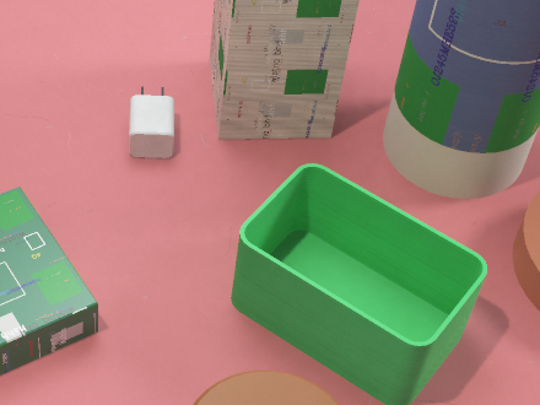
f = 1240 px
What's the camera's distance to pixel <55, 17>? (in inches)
32.3 inches.
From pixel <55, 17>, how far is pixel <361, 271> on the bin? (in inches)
11 inches.
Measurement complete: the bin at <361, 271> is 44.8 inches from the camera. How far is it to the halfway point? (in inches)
22.4 inches.
